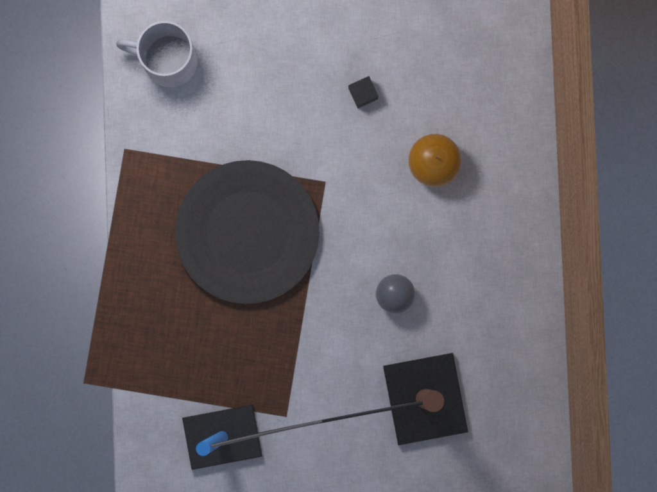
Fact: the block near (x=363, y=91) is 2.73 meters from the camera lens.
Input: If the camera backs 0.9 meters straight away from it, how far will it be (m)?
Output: 3.63 meters
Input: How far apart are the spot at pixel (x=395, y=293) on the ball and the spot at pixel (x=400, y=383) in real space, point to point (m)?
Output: ~0.14 meters
